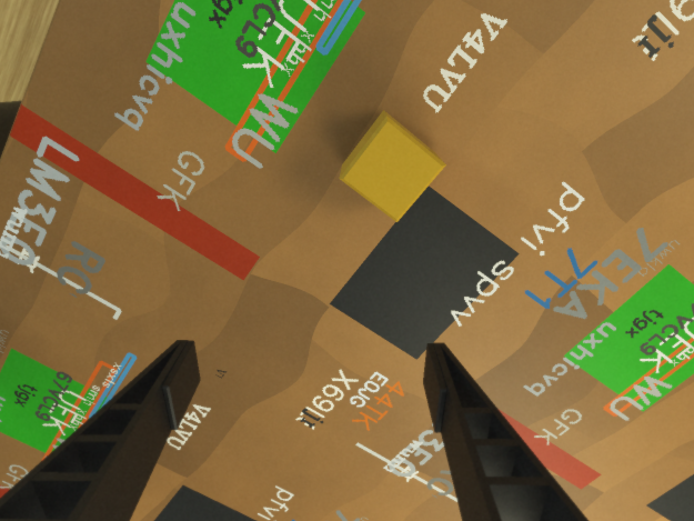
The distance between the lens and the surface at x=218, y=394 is 28 centimetres.
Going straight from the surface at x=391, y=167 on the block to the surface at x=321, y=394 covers 16 centimetres.
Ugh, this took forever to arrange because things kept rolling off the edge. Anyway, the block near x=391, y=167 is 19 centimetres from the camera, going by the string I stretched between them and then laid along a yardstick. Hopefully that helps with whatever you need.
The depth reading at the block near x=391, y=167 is 19 centimetres.
